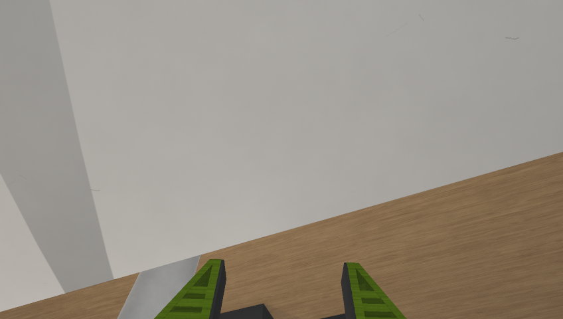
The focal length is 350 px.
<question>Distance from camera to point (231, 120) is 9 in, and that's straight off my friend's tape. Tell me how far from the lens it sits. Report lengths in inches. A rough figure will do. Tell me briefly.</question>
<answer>Based on your figure, 9 in.</answer>
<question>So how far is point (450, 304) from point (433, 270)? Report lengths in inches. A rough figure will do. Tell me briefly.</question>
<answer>I get 8 in.</answer>
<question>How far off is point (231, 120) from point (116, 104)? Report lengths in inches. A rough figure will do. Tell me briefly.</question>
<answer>It comes to 3 in.</answer>
